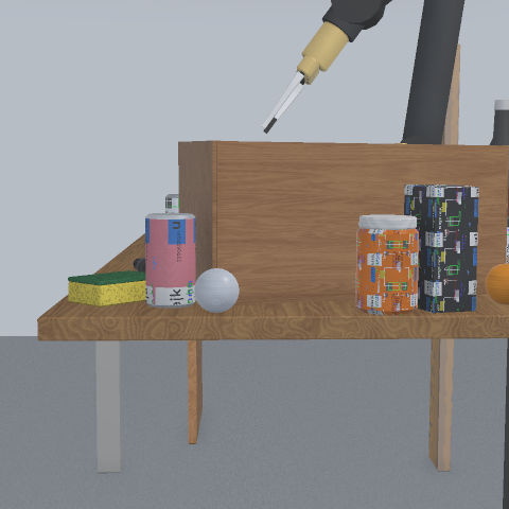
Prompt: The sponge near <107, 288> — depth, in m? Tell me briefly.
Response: 1.32 m or so.

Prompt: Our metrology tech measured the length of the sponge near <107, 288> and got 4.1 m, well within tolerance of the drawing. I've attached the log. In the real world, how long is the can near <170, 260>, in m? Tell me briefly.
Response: 0.12 m.

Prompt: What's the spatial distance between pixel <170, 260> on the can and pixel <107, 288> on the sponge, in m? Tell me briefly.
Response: Somewhere around 0.1 m.

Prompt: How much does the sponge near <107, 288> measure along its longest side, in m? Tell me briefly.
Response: I think there's been a mix-up: it looks like 0.1 m, not 4.1 m.

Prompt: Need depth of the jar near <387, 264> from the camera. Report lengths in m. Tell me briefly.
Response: 1.27 m.

